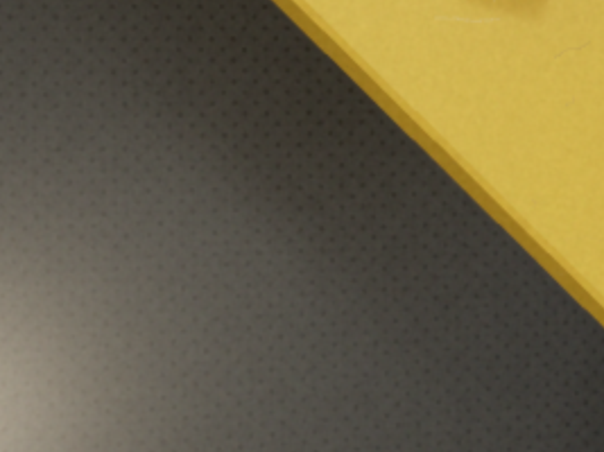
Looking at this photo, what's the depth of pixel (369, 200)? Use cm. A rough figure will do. That's 111 centimetres.
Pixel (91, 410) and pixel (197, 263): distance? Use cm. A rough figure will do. Roughly 14 centimetres in a straight line.
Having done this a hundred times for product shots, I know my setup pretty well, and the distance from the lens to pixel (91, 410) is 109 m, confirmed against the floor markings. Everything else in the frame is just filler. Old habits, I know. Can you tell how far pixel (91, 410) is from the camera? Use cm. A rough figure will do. It looks closer to 109 centimetres, so I'd double-check that 109 m.
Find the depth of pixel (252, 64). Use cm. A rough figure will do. It's roughly 109 centimetres from the lens.
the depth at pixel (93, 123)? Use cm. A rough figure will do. Around 107 centimetres.
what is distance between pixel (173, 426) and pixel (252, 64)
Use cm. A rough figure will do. They're about 30 centimetres apart.
